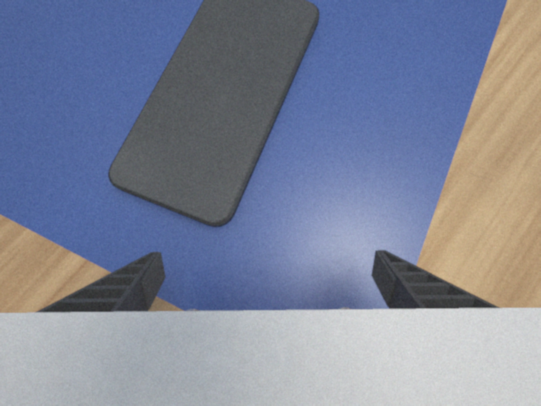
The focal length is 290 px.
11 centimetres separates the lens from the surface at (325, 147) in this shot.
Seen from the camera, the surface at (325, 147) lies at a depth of 11 centimetres.
